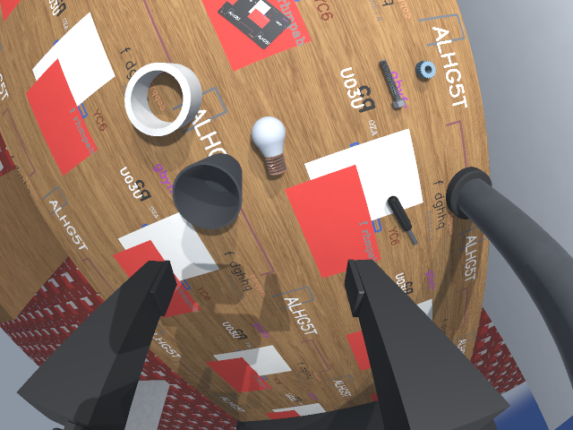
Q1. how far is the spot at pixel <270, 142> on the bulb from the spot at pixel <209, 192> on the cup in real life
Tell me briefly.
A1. Close to 12.5 cm.

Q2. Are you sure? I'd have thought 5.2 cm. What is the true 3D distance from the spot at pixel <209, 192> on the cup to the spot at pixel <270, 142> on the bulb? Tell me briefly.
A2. About 12.5 cm apart.

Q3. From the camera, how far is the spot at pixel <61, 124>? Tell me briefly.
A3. 35.3 cm from the camera.

